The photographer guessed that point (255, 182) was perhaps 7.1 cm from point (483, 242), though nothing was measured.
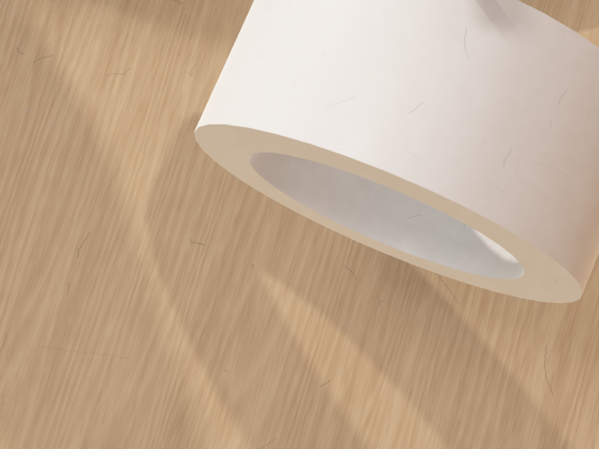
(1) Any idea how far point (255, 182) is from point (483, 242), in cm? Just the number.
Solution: 6.5
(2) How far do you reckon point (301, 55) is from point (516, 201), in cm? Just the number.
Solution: 5.9
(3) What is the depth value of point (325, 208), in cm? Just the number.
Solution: 40
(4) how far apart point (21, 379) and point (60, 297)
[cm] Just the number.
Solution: 3.2
